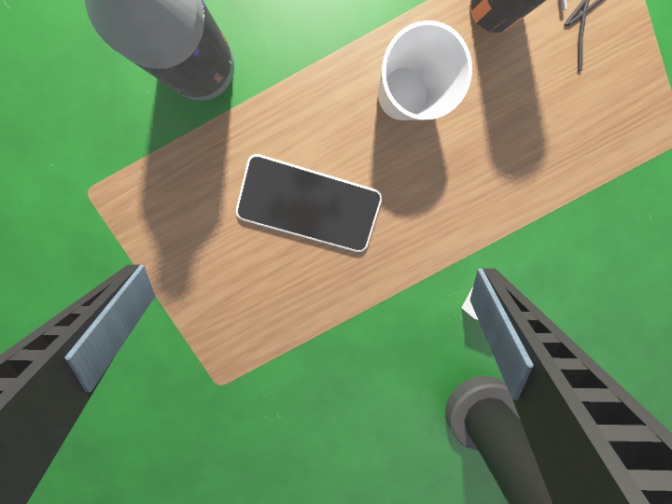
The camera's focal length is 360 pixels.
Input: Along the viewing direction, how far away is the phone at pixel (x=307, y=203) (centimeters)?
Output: 37.7
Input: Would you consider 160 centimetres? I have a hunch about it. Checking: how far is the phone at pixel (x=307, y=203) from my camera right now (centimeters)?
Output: 37.7
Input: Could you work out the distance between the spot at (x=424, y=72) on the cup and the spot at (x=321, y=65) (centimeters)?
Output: 10.1
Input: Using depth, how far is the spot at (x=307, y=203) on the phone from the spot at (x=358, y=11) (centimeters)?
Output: 19.2
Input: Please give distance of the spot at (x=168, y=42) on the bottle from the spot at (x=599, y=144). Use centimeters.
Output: 42.7
